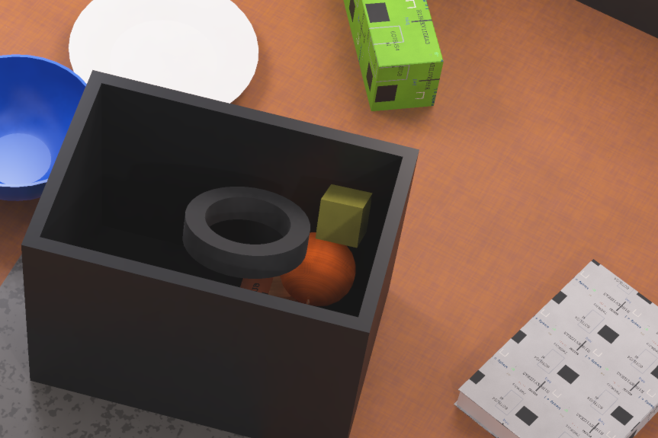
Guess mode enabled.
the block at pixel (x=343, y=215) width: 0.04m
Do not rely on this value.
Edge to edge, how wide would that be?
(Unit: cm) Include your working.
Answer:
Depth ≈ 170.1 cm
Opposite edges: (319, 210), (367, 221)
Size in pixels = √((367 - 319)² + (221 - 210)²) = 49 px
Focal length ≈ 1930 px
Real size = depth × size in pixels / focal length = 170.1 × 49 / 1930 = 4.3 cm
